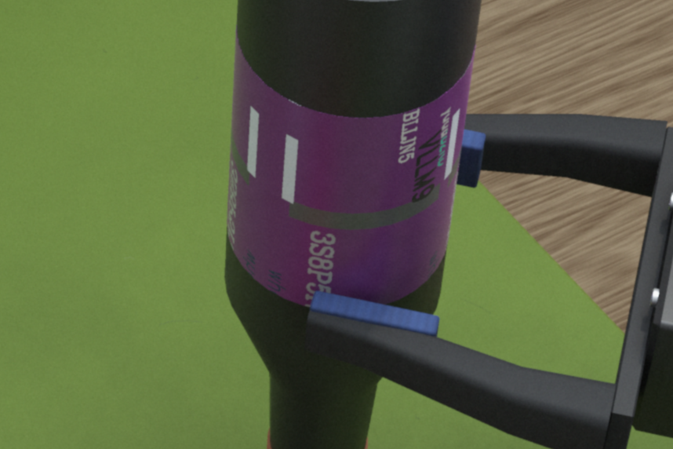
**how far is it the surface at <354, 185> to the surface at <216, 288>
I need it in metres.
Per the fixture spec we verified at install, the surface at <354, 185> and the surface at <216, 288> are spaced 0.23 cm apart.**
Roughly 0.23 meters. The 0.23 cm figure must have the wrong number or unit.

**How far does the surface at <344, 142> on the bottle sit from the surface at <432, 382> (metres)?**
About 0.074 meters.

